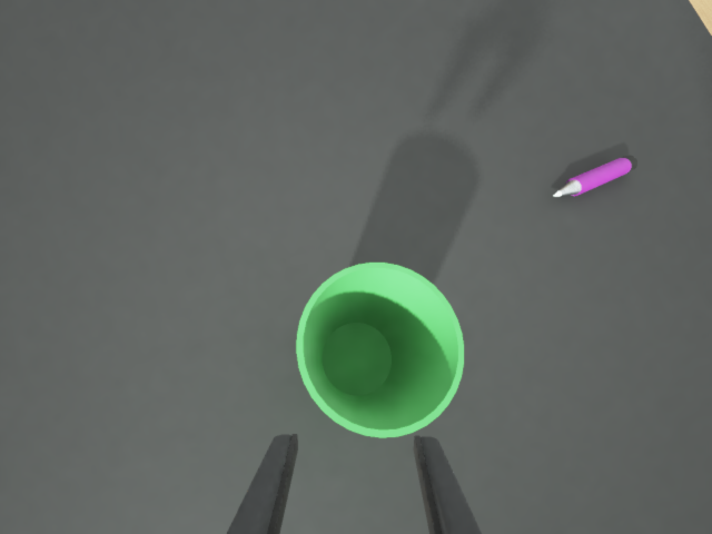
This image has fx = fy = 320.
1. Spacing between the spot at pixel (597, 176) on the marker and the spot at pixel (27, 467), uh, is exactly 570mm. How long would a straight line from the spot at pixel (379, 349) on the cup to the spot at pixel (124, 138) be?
approximately 323mm
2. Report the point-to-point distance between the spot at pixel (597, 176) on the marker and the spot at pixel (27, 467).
570mm
